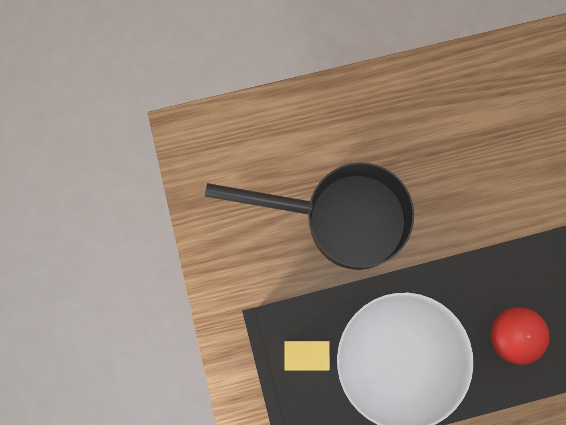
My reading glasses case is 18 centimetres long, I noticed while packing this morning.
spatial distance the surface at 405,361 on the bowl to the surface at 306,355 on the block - 13.6 centimetres
